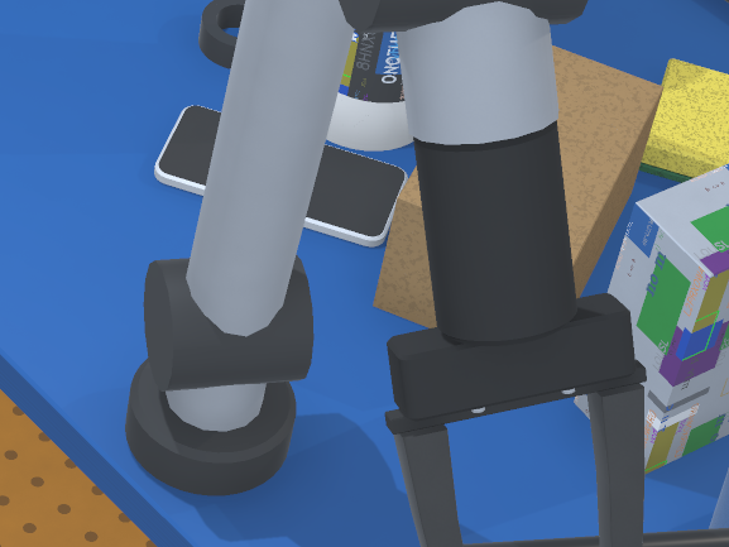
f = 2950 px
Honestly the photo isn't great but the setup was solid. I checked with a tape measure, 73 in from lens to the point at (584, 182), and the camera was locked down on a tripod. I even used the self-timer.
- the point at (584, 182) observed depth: 73 in.
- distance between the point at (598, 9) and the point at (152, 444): 22.7 in.
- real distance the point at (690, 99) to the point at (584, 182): 8.4 in.
